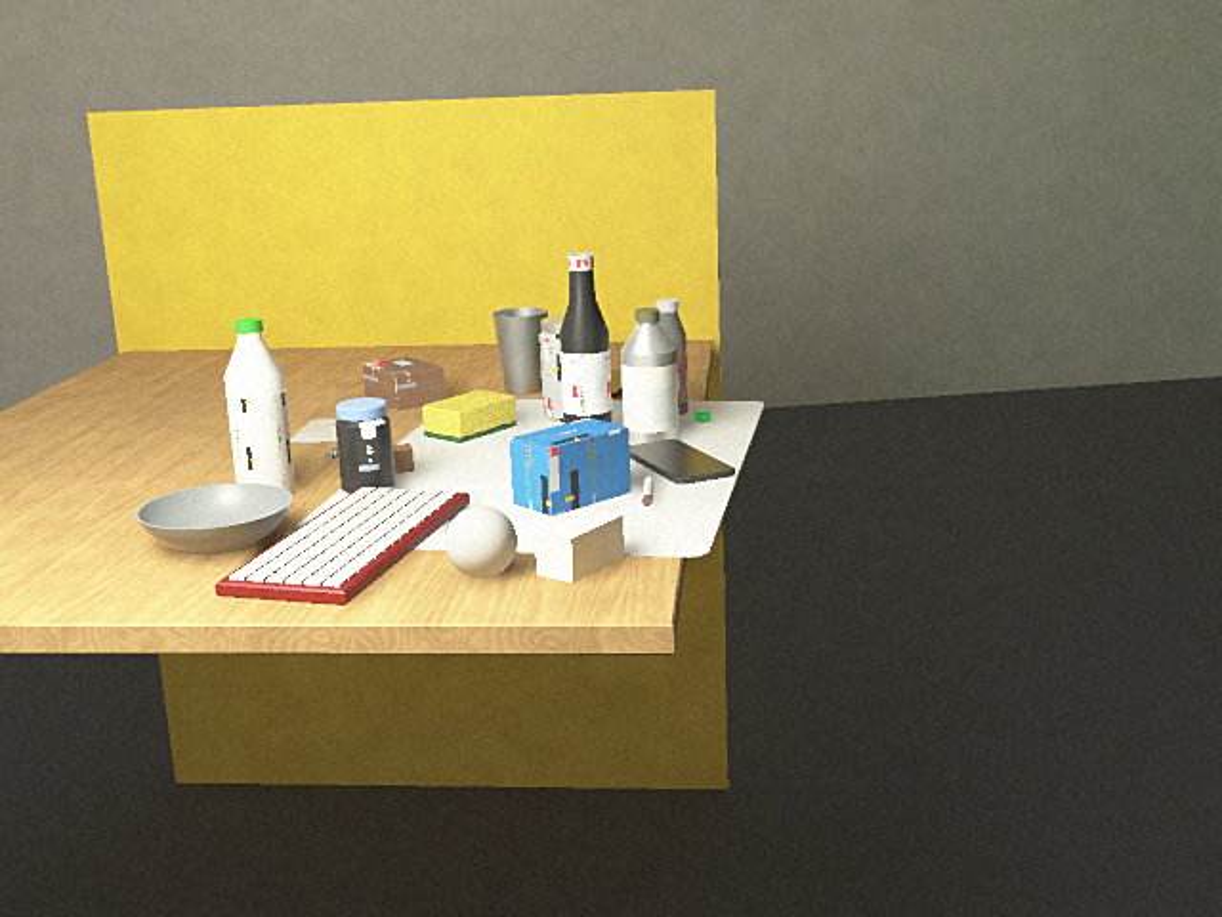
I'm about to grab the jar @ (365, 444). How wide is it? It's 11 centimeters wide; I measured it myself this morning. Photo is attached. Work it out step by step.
Real span = 11.0 cm (given)
Answer: 11.0 cm
